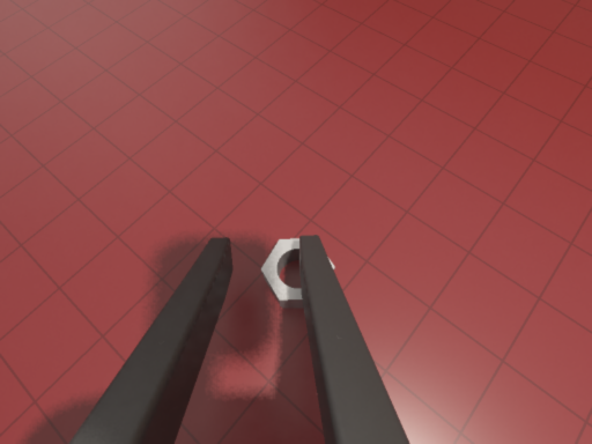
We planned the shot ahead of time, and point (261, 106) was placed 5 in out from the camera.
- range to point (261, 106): 5 in
